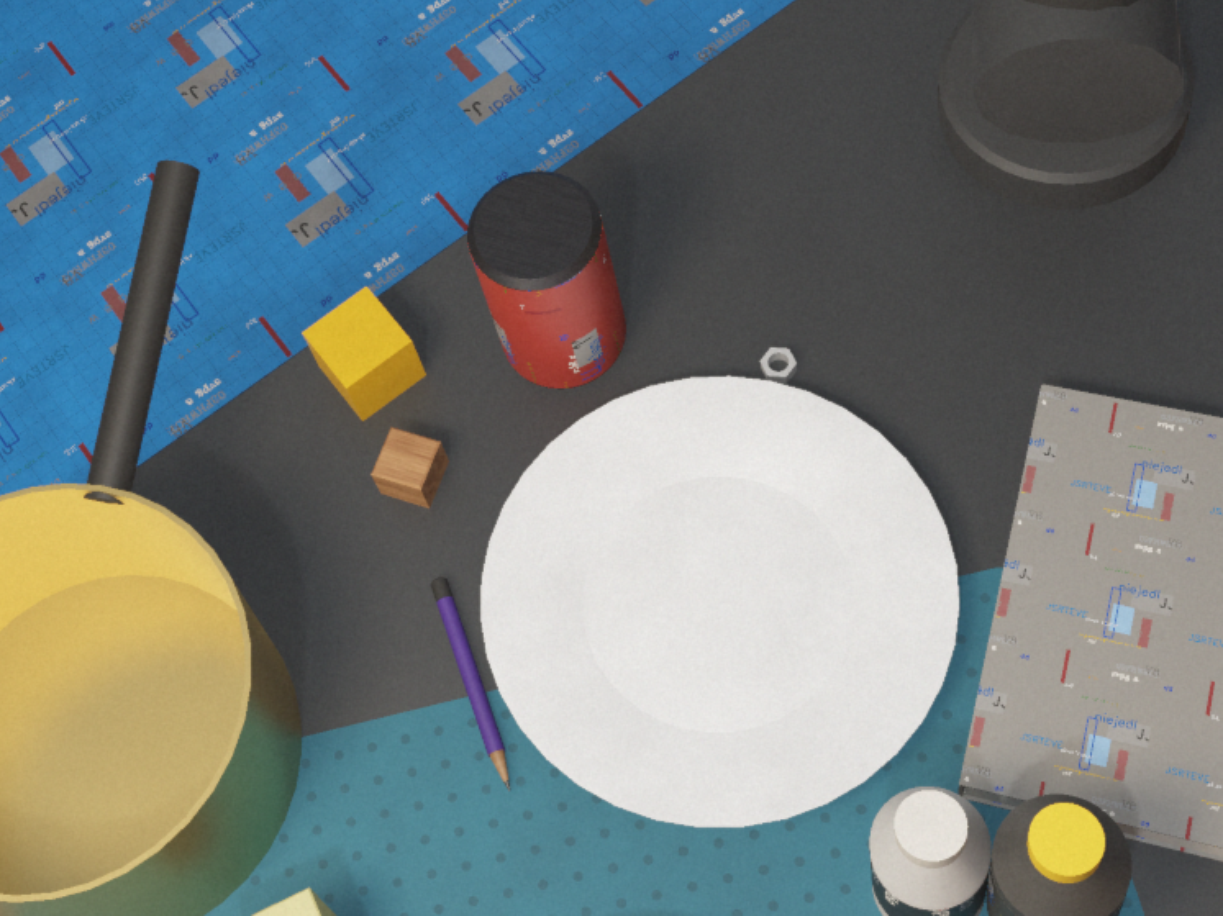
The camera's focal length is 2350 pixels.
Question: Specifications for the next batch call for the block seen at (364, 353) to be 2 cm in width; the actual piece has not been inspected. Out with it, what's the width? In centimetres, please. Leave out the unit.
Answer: 4.4

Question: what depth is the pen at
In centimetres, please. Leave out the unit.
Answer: 115.6

